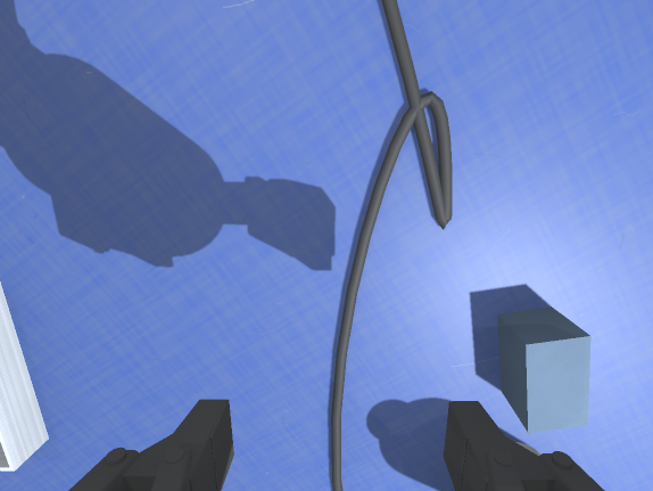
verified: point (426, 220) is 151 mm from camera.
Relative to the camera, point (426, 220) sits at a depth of 151 mm.
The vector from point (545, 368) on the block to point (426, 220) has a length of 78 mm.
